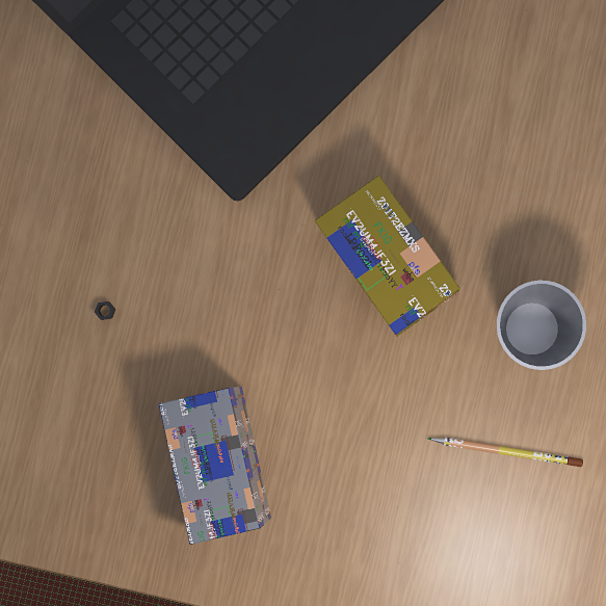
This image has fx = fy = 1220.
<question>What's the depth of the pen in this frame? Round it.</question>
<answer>Its depth is about 113 cm.</answer>
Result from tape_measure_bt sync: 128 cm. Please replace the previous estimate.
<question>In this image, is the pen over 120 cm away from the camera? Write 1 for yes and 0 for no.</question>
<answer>1</answer>
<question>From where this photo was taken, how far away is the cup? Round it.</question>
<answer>129 cm from the camera.</answer>
